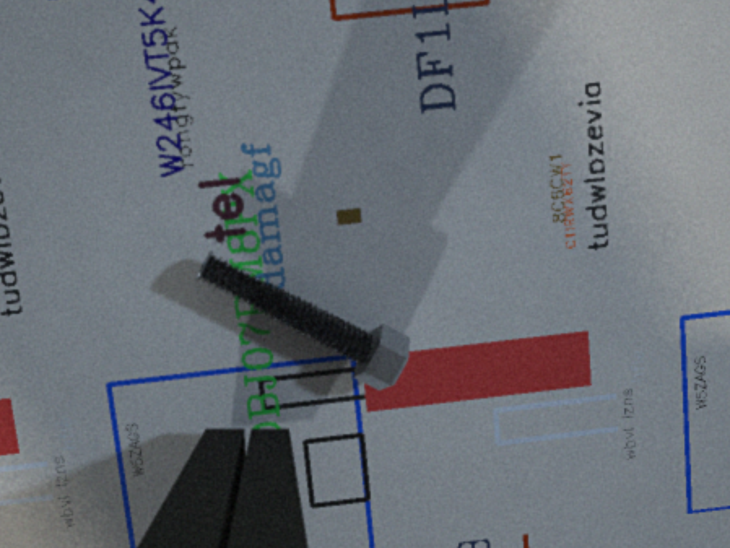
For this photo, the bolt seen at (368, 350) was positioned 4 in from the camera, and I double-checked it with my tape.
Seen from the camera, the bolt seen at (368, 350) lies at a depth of 4 in.
